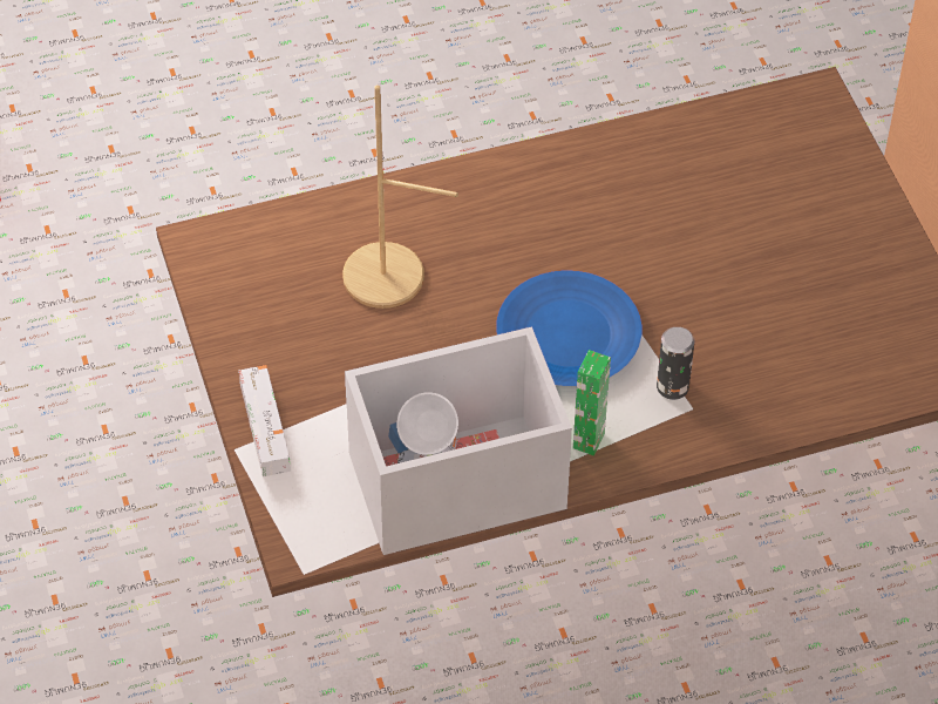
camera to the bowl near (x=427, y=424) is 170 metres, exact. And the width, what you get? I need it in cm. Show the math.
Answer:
170 metres can't be right, so I'll go by the picture.
Depth ≈ 408.2 cm
Endpoints: (398, 423), (457, 423)
Apparent size = 457 − 398 = 59 px
Focal length ≈ 2660 px
Real size = depth × apparent size ÷ focal length = 408.2 × 59 ÷ 2660 = 9.1 cm
